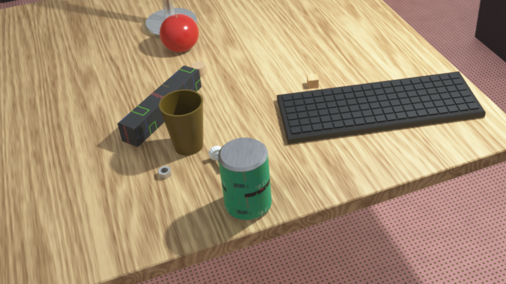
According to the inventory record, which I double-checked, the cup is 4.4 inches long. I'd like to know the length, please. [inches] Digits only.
4.4
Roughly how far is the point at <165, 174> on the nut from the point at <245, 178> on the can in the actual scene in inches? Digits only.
7.6
